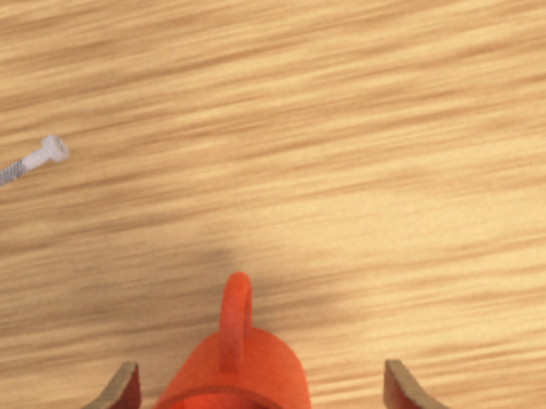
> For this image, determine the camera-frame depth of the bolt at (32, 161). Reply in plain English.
Maybe 21.5 cm.
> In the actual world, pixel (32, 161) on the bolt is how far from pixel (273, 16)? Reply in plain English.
They're about 16.3 cm apart.
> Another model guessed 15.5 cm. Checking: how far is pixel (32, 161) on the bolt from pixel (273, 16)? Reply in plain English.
16.3 cm
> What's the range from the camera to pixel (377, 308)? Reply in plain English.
21.7 cm.
